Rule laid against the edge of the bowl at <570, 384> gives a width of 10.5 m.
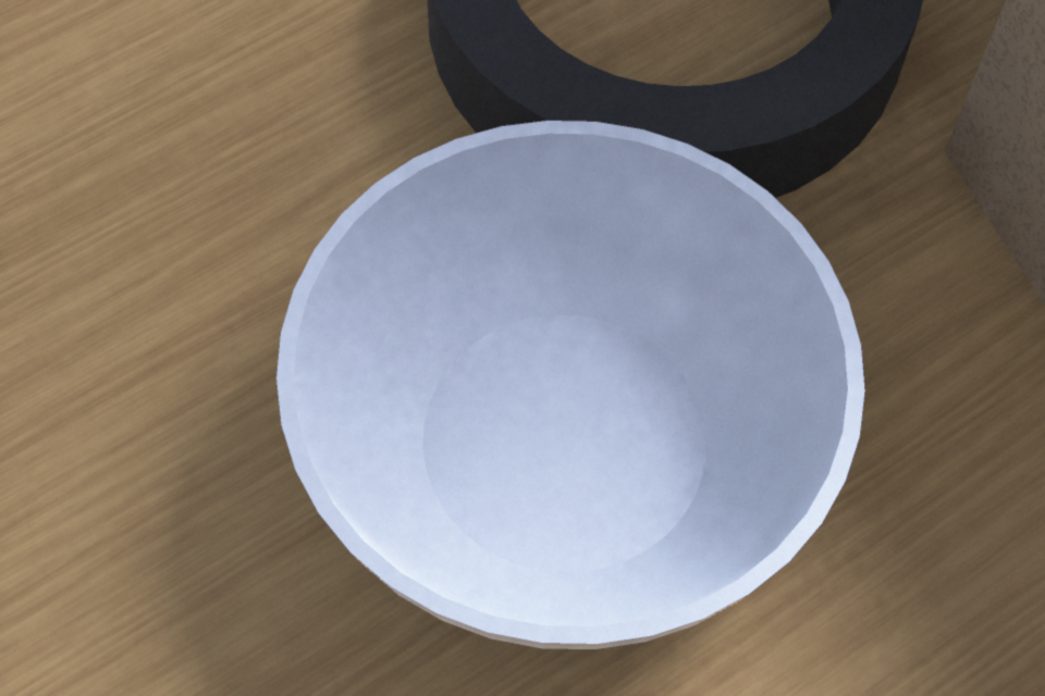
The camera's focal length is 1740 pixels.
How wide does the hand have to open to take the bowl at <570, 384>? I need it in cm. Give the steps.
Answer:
10.5 m can't be right, so I'll go by the picture.
Depth ≈ 31.2 cm
Edge pixels: (355, 555), (784, 209)
Size in the image = √((784 − 355)² + (555 − 209)²) = 551 px
Real size = depth × size in the image ÷ focal length = 31.2 × 551 ÷ 1740 = 9.9 cm
